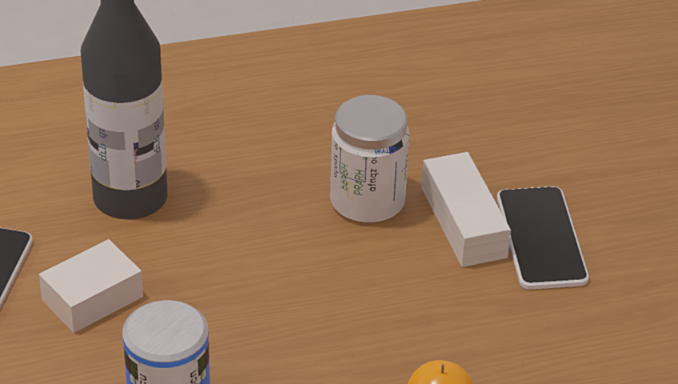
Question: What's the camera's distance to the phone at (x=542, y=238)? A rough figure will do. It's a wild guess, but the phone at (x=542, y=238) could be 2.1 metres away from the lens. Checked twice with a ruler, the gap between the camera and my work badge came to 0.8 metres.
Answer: 1.9 metres

